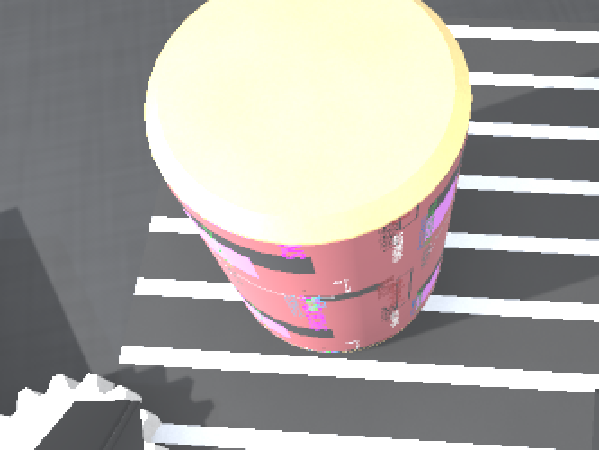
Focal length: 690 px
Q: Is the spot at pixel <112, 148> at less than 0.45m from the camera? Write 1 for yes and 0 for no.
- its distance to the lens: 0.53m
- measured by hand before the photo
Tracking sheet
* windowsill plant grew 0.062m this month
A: 0
